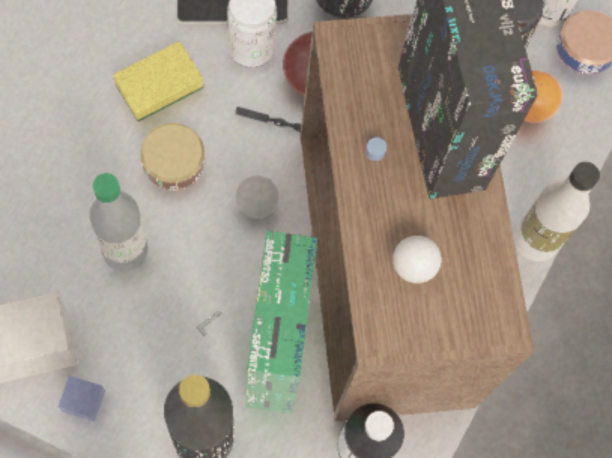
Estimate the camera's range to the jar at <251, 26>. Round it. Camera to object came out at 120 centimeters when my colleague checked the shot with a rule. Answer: 120 centimeters
